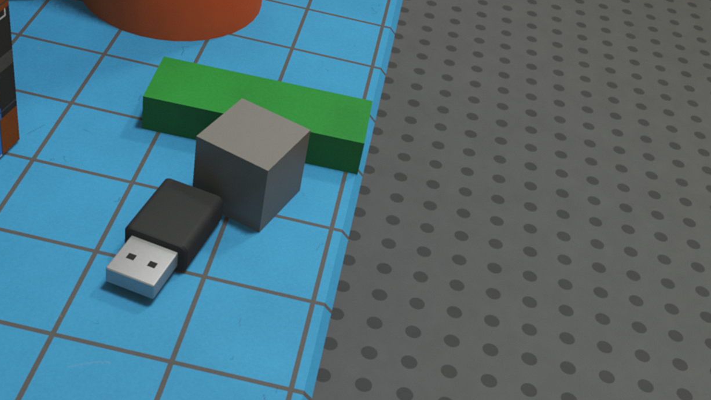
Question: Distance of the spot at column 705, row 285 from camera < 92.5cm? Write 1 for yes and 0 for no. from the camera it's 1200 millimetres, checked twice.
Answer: 0

